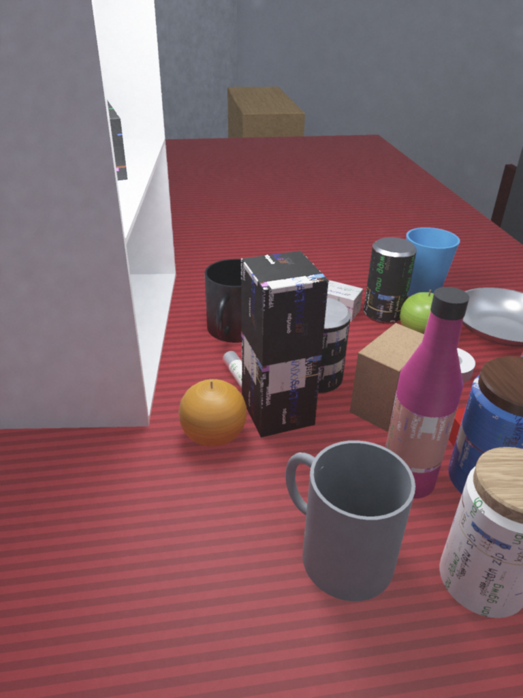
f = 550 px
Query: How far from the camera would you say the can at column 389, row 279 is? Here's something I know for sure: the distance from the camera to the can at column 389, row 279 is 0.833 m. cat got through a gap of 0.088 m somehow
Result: 0.833 m
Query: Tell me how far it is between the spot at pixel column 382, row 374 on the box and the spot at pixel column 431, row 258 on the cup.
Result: 0.332 m
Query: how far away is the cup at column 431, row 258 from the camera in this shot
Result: 0.888 m
